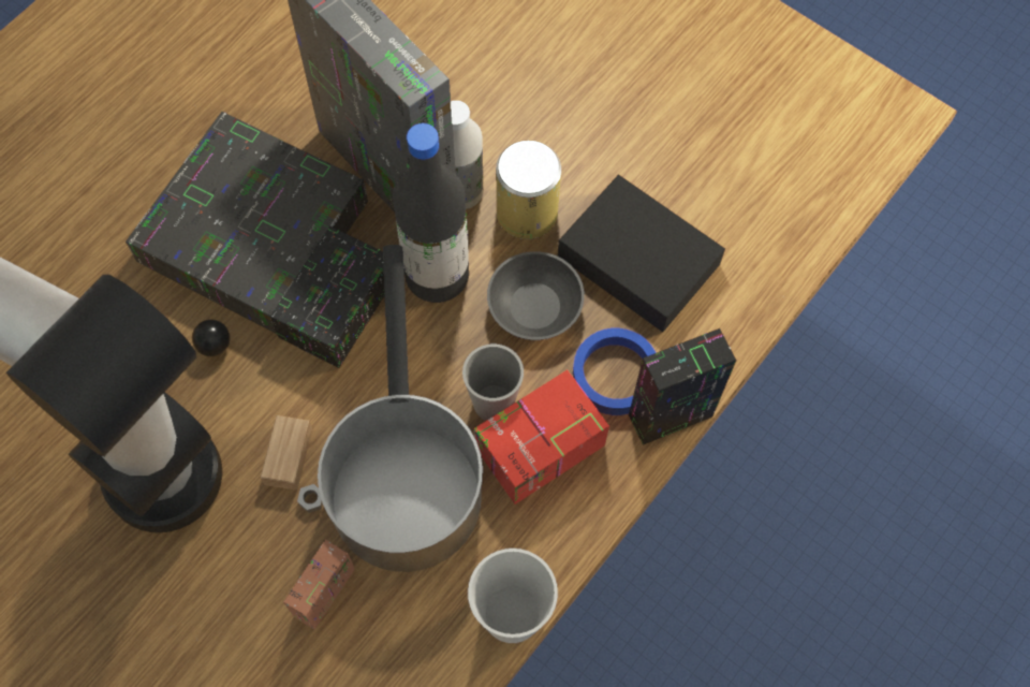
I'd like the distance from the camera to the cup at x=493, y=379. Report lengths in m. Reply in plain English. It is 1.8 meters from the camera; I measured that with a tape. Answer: That's 1.8 meters.
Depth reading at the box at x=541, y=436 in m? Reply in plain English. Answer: 1.7 meters.
